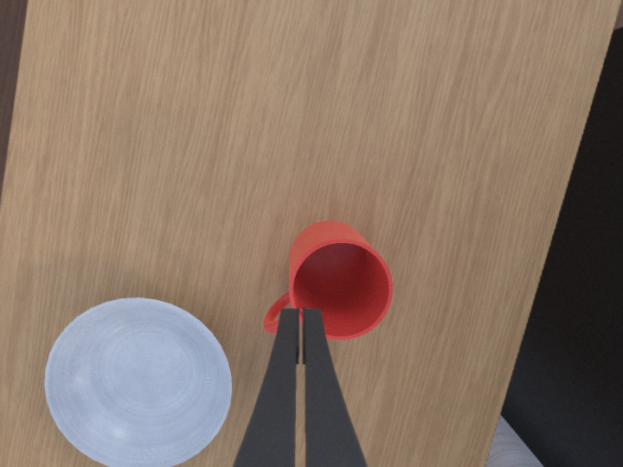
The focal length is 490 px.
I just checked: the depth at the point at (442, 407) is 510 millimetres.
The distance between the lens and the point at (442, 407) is 510 millimetres.
